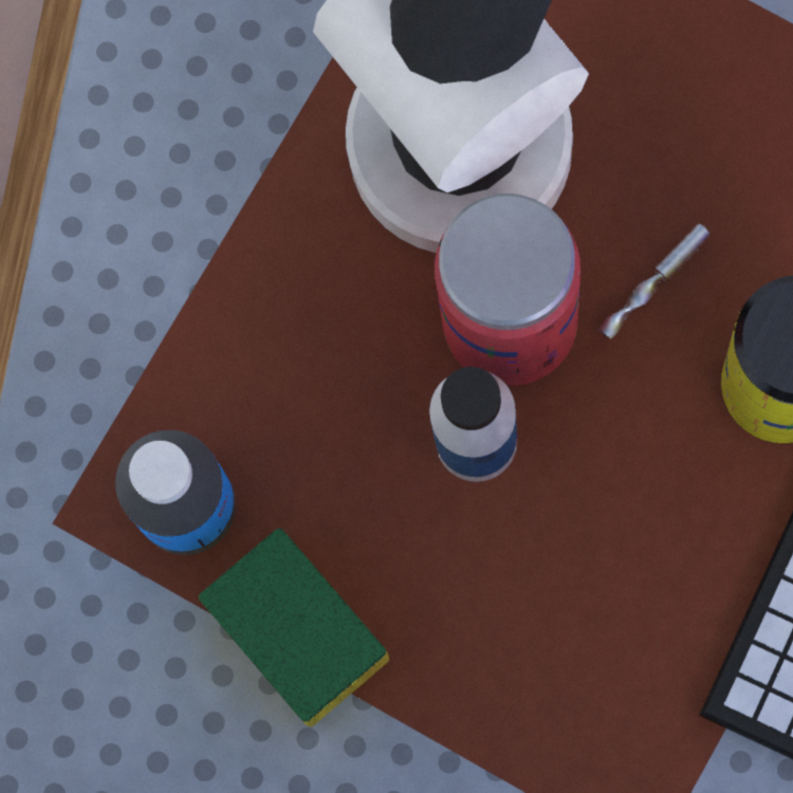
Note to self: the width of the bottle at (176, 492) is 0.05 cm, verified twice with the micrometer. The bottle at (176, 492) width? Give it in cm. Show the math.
0.05 cm can't be right, so I'll go by the picture.
Distance from the camera ≈ 152.7 cm
Edges: (133, 521), (219, 464)
Span in pixels = √((219 − 133)² + (521 − 464)²) = 103 px
Focal length ≈ 3000 px
Actual span = distance from the camera × span in pixels ÷ focal length = 152.7 × 103 ÷ 3000 = 5.2 cm
